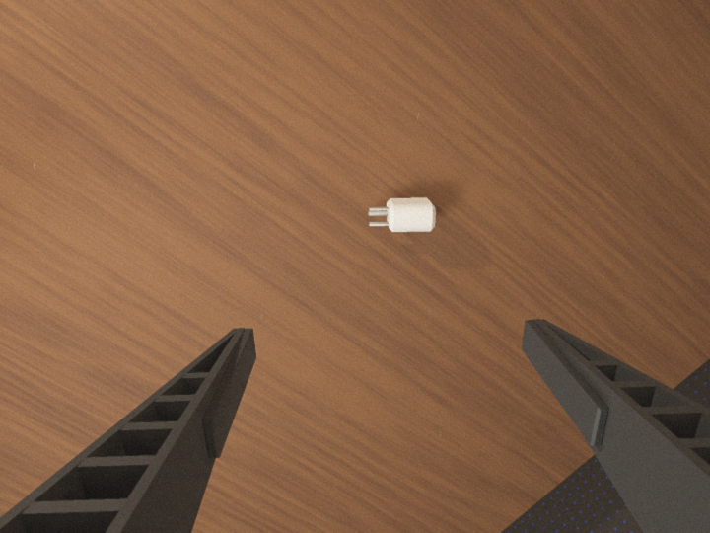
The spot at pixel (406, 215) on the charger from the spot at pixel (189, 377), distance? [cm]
26.2 cm
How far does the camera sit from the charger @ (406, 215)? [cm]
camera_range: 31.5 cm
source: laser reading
31.5 cm
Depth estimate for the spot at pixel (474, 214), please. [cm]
35.1 cm
